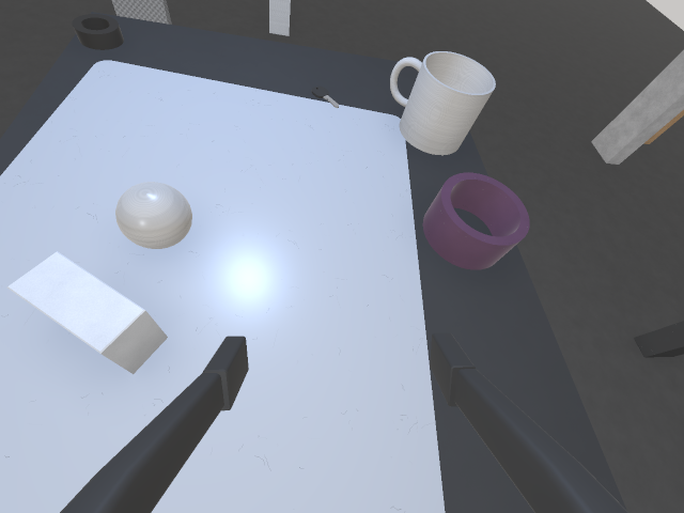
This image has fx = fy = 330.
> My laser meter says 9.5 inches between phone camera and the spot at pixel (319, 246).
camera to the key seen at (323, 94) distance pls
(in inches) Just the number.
13.3
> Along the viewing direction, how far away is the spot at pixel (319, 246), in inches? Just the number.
9.5
